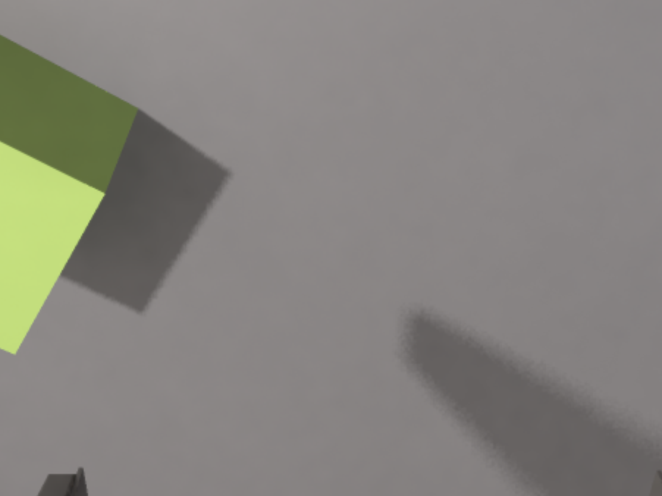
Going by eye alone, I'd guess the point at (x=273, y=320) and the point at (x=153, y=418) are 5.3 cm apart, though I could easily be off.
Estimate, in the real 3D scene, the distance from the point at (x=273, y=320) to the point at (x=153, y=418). 5.4 cm
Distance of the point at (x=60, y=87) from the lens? 21.4 cm
